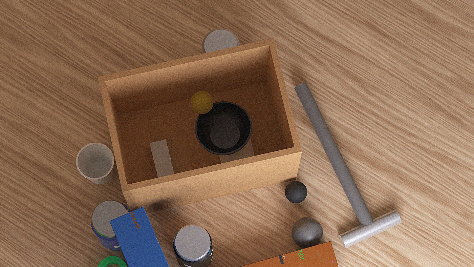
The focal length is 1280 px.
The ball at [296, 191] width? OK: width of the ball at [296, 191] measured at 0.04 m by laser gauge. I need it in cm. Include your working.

Physical span = 4.0 cm (from the question)
No estimate is needed, so the answer is 4.0 cm.
